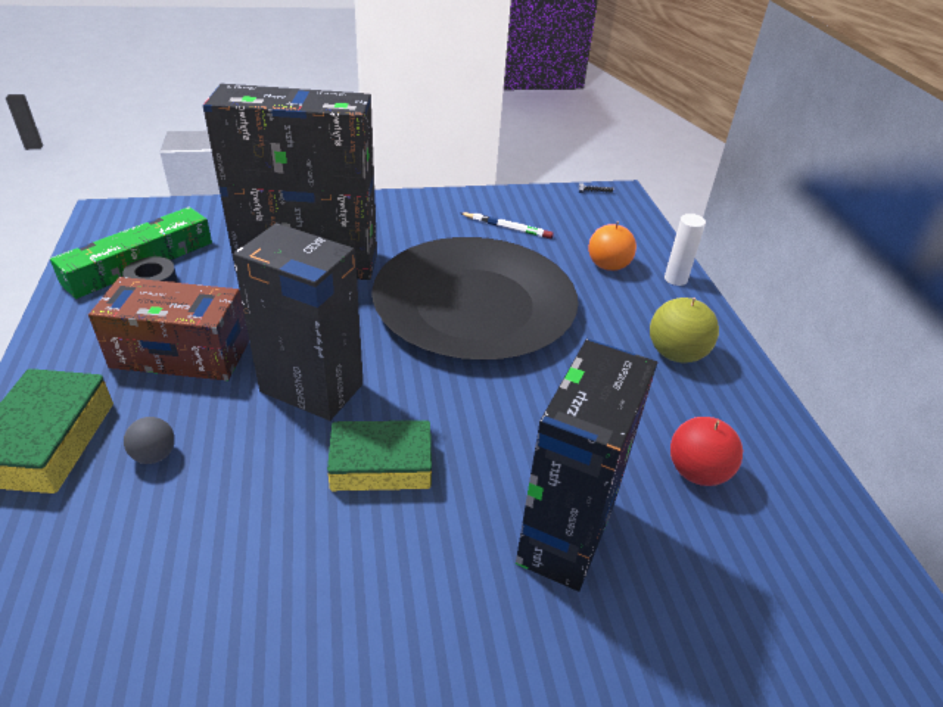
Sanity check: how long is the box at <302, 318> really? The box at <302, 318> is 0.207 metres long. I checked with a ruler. 0.207 metres.
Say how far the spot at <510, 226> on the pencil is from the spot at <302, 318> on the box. Roughly 0.511 metres.
